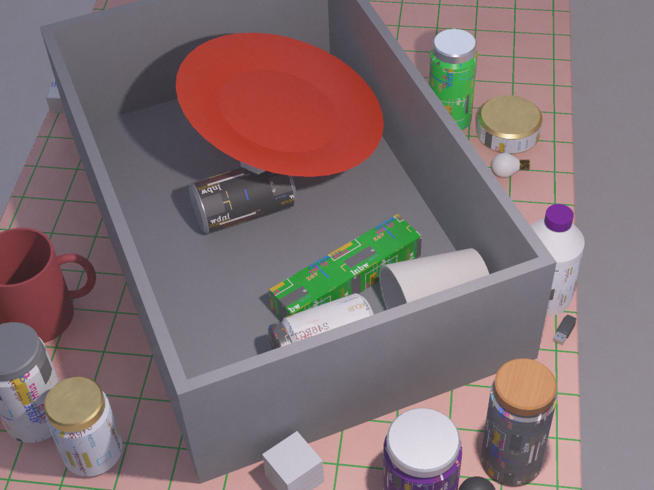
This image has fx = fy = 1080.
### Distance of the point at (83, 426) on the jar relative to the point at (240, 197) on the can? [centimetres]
37 cm or so.

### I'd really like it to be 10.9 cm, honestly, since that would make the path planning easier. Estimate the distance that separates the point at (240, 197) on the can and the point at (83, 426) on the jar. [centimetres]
roughly 37 cm

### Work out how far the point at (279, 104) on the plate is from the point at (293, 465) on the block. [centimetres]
About 47.6 cm apart.

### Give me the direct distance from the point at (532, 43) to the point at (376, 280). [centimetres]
Approximately 50.7 cm.

